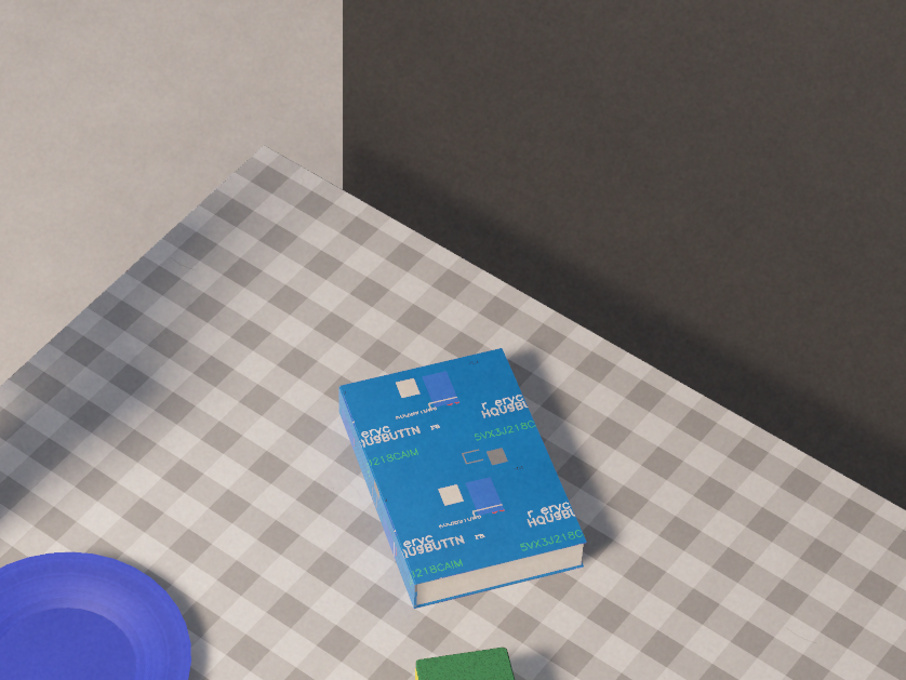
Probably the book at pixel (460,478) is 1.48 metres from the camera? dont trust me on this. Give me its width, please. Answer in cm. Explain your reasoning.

Distance from the camera ≈ 199.7 cm
Edge pixels: (376, 508), (544, 444)
Apparent span = √((544 - 376)² + (508 - 444)²) = 180 px
Focal length ≈ 2740 px
Actual span = distance from the camera · apparent span / focal length = 199.7 · 180 / 2740 = 13.1 cm
